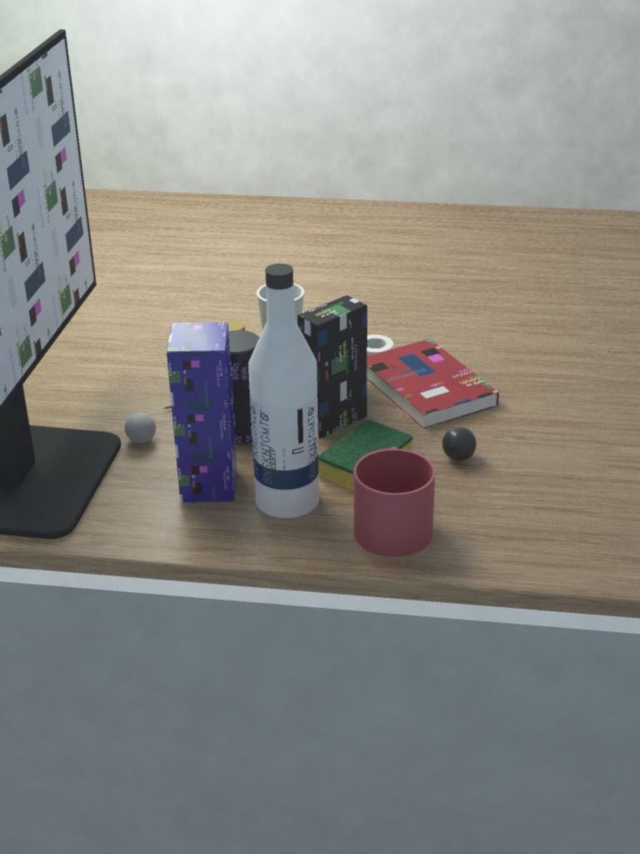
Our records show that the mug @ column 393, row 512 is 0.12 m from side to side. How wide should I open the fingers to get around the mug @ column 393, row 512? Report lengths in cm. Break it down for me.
Actual span ≈ 12.0 cm (given)
No estimate is needed, so the answer is 12.0 cm.
